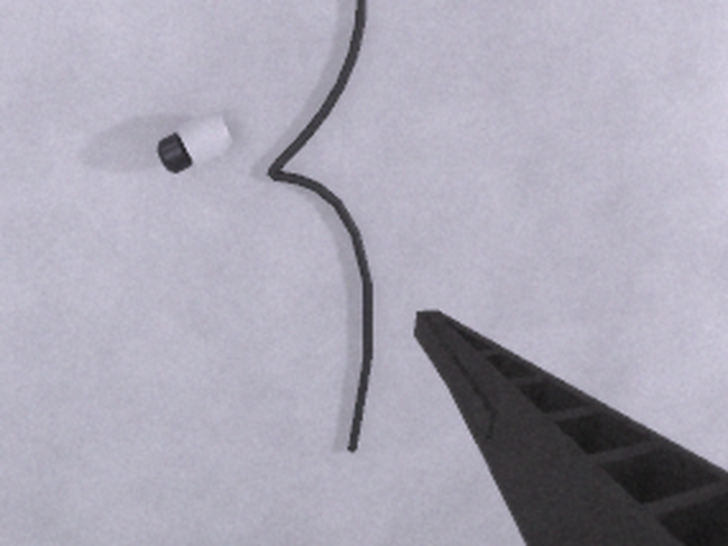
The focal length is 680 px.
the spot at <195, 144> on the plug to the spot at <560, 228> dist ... 21.1 centimeters
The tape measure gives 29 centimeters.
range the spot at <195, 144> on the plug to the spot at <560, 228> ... 29 centimeters
